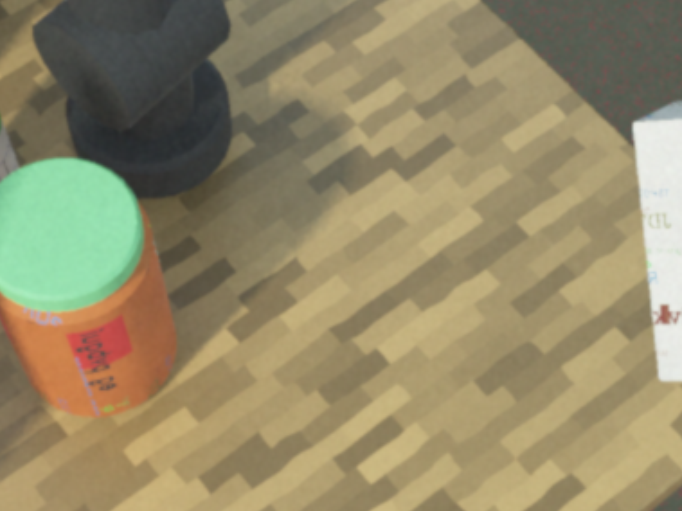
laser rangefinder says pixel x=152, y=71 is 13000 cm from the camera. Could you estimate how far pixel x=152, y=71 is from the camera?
I think there's been a mix-up: it looks like 76 cm, not 13000 cm.
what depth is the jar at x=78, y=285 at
about 67 cm
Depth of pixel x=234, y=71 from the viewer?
about 89 cm
